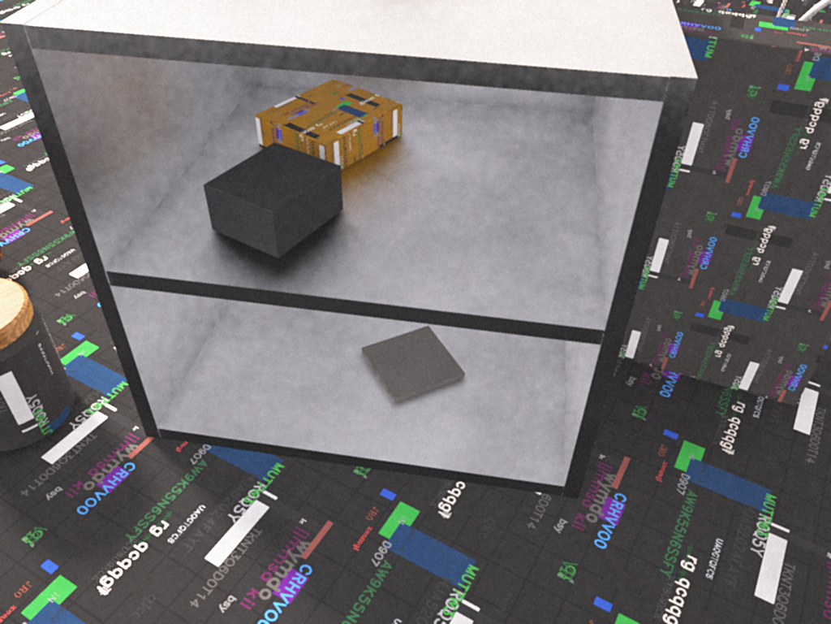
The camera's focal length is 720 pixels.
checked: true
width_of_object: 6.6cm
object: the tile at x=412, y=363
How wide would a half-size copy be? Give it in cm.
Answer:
3.3cm
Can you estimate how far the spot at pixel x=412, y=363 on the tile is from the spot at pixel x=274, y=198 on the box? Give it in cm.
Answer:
21cm
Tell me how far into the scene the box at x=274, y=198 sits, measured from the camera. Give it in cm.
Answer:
45.9cm
